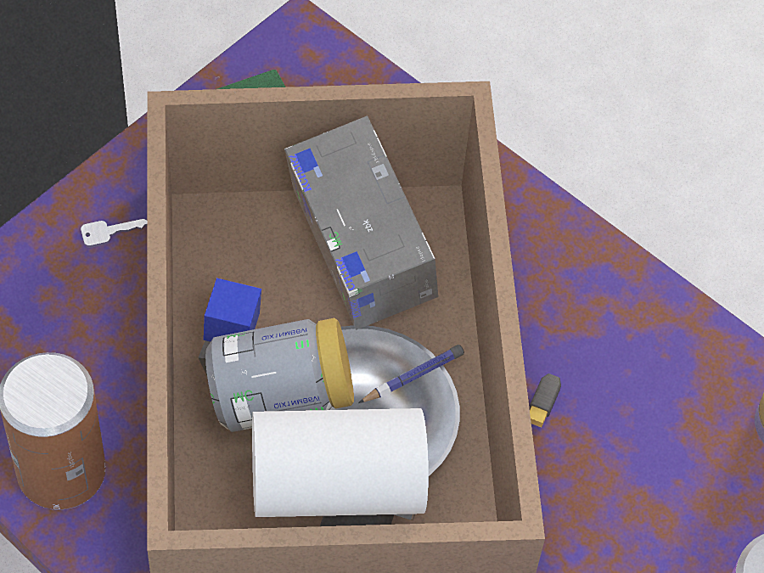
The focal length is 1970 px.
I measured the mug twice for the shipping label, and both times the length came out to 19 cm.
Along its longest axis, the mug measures 19 cm.
